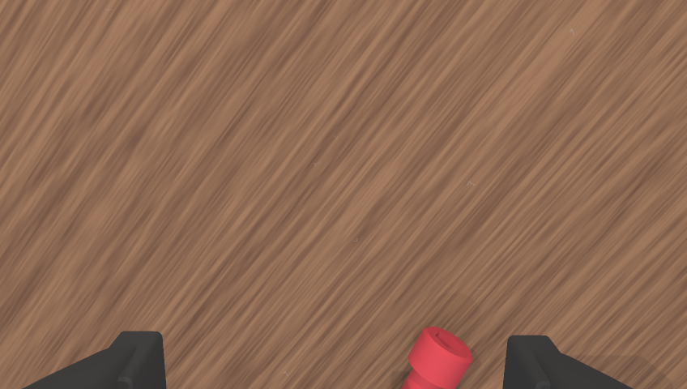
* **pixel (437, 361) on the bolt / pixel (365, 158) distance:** 0.09 meters
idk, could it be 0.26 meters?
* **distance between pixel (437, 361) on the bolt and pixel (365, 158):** 0.09 meters
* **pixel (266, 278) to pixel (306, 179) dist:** 0.05 meters
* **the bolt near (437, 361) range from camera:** 0.22 meters
